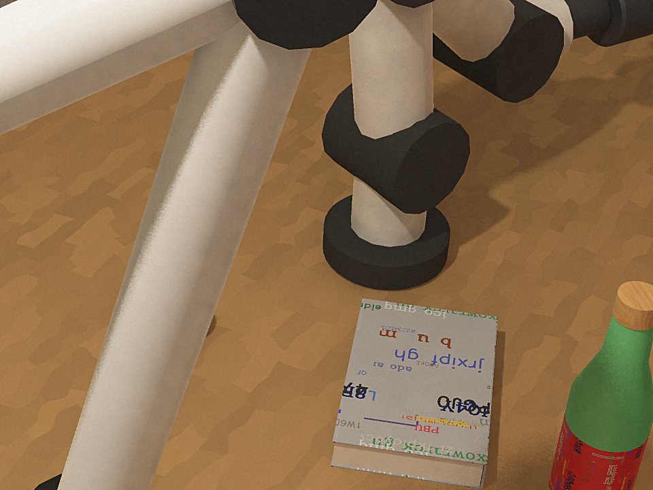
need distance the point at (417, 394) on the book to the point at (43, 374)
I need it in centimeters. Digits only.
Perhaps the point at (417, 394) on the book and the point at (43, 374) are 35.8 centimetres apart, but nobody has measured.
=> 31.8
